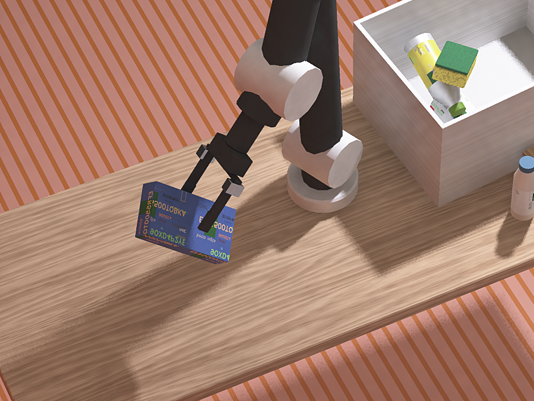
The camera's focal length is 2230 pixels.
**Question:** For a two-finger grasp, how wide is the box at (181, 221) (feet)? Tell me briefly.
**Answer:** About 0.3 ft across.

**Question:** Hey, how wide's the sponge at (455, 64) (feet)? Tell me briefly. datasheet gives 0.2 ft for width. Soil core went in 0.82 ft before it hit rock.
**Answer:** 0.2 ft

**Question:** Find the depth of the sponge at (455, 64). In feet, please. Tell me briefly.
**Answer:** It's 12.4 ft away.

